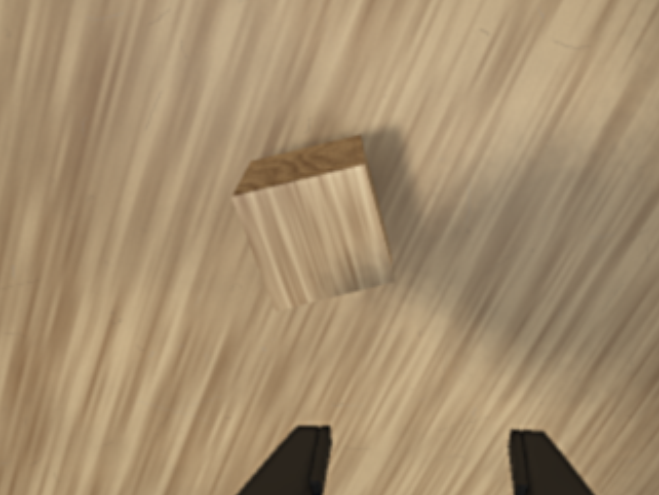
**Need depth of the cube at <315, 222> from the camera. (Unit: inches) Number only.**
7.2

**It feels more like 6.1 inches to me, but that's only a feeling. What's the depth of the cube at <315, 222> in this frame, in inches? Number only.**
7.2

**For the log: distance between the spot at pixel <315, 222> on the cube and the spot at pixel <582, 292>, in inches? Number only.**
5

